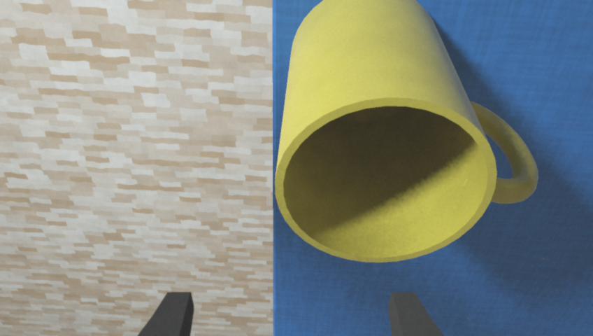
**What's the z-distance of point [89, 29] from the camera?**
about 104.4 centimetres

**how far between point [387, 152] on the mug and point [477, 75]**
about 6.5 centimetres

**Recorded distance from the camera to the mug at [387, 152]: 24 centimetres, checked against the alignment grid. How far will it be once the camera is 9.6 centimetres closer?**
14.4 centimetres

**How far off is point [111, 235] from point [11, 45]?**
about 63.4 centimetres

